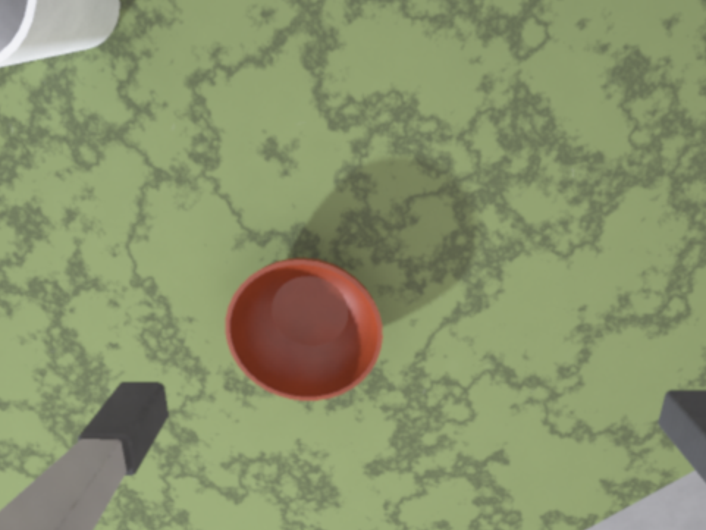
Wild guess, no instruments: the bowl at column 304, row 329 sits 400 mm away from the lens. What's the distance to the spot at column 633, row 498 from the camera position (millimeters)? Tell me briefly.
Depth: 415 mm.
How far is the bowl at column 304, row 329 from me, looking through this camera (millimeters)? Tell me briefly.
Somewhere near 371 mm.
